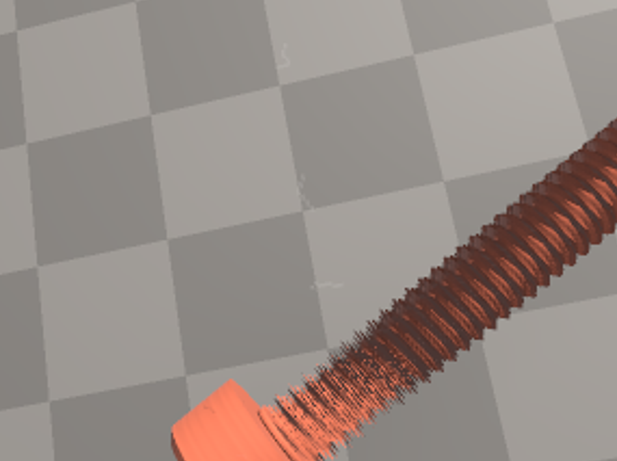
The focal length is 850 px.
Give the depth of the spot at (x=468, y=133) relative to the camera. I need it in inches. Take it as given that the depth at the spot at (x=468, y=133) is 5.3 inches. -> 5.3
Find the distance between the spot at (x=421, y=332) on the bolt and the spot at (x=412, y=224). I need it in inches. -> 1
